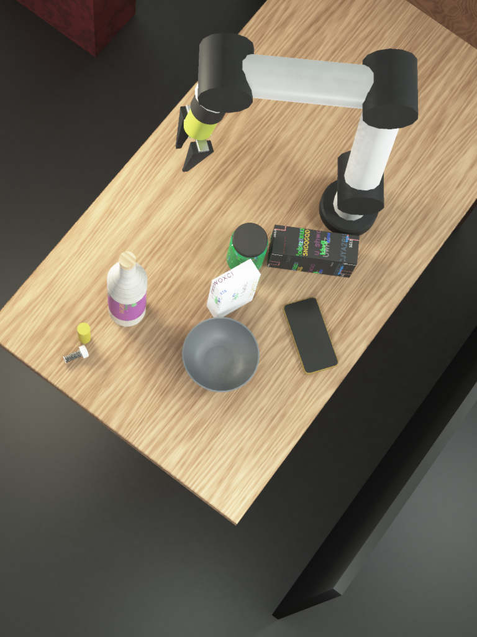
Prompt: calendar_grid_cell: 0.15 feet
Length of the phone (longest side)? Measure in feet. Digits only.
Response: 0.5

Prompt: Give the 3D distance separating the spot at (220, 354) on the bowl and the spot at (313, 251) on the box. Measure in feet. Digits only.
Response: 0.9

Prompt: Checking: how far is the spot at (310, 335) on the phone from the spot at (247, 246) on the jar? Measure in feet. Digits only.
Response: 0.8

